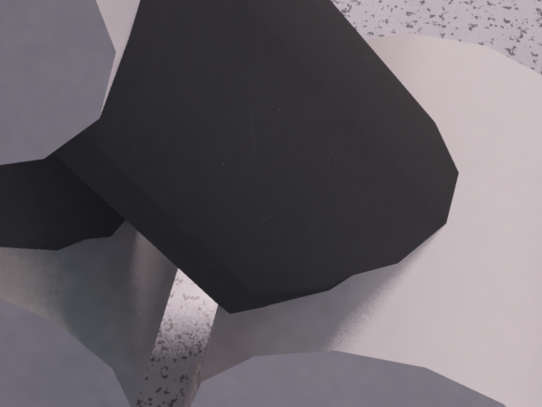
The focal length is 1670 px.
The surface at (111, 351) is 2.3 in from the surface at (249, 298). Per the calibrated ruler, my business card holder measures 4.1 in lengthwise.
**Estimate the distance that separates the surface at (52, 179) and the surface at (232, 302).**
2.5 in

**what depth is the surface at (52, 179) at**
19.2 in

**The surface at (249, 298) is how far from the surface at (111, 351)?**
2.3 in

